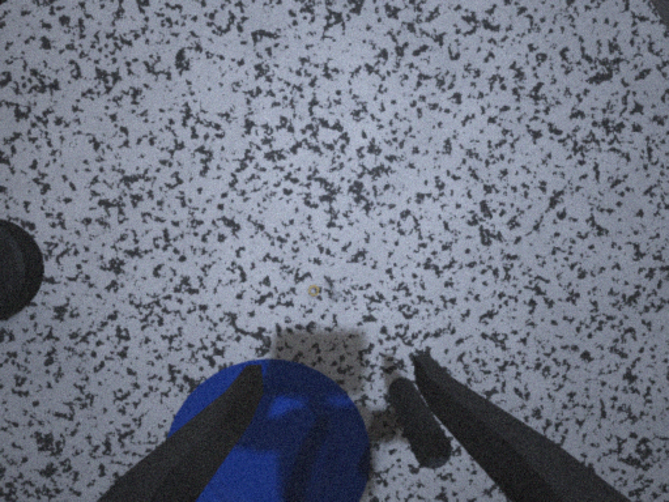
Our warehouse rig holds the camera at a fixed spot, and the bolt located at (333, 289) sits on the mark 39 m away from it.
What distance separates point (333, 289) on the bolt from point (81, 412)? 0.262 m
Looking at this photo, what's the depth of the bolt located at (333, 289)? Roughly 0.265 m. The 39 m figure must have the wrong number or unit.
